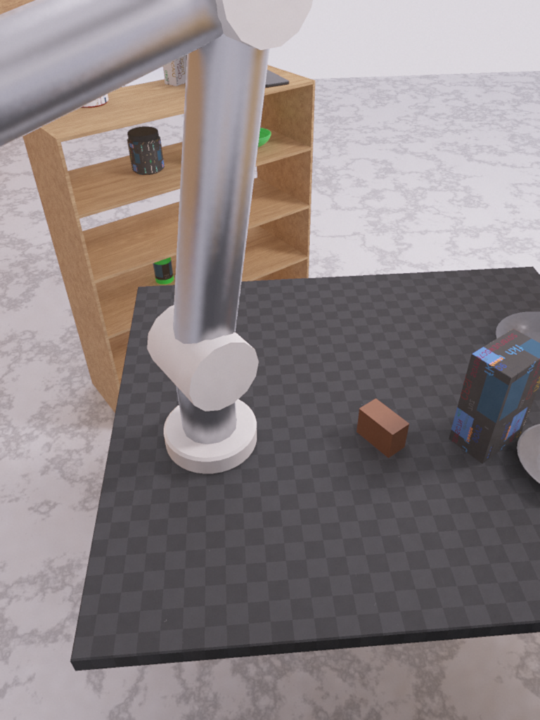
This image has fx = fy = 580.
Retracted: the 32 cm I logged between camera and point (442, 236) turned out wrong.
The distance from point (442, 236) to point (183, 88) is 159 cm.
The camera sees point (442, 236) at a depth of 271.4 cm.
